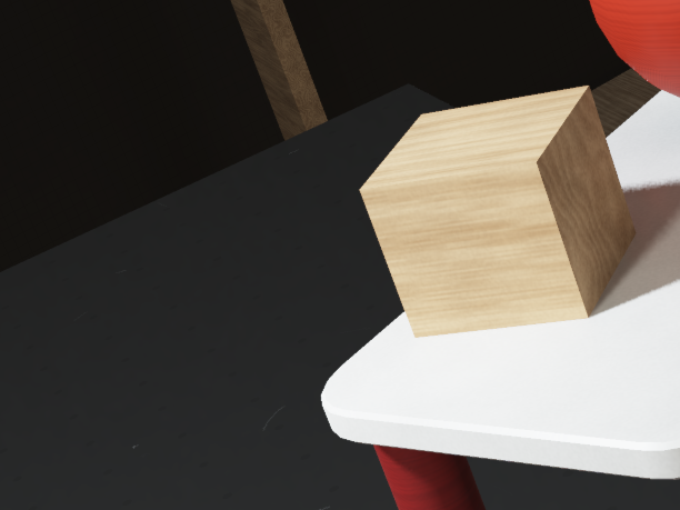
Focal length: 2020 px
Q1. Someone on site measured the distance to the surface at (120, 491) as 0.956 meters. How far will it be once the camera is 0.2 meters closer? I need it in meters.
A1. 0.756 meters

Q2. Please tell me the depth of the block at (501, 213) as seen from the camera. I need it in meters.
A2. 0.406 meters

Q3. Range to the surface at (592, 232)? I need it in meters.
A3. 0.418 meters

